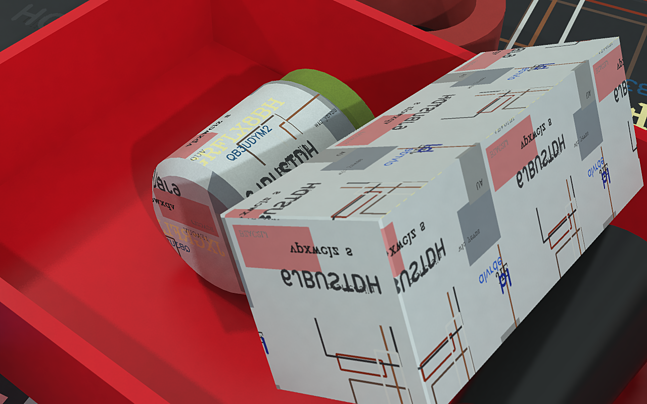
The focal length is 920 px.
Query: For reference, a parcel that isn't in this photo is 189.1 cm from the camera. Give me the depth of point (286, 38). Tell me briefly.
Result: Roughly 56 cm from the viewpoint.
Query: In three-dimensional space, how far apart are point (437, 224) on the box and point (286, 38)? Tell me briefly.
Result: Just about 28.3 cm.
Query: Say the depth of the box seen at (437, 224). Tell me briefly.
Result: Somewhere near 30.5 cm.
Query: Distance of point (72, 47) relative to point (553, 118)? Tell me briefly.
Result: Somewhere around 27.2 cm.
